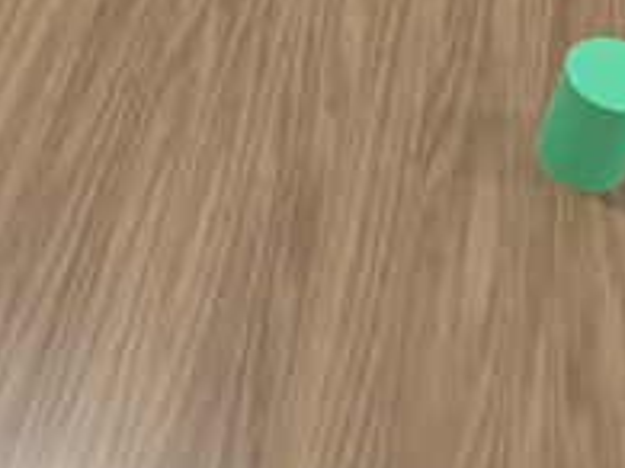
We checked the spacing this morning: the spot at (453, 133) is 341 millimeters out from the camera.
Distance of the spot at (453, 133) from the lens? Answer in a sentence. The camera sees the spot at (453, 133) at a depth of 341 millimeters.
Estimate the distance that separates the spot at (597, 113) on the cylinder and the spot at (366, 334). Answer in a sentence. The 3D distance between the spot at (597, 113) on the cylinder and the spot at (366, 334) comes to 76 millimeters.
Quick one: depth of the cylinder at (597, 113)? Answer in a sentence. The range from the camera to the cylinder at (597, 113) is 313 millimeters.
